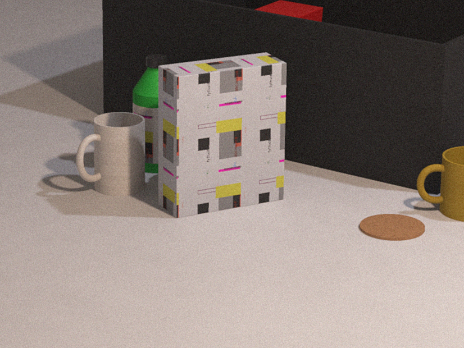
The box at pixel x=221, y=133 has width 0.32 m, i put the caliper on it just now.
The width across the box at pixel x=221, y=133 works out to 0.32 m.
